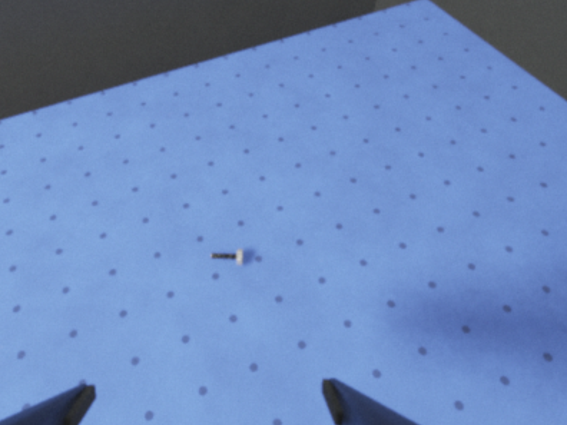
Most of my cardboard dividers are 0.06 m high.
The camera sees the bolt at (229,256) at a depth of 0.357 m.
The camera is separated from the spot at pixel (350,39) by 0.629 m.
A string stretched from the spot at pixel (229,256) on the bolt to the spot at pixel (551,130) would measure 0.487 m.
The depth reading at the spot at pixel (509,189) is 0.453 m.
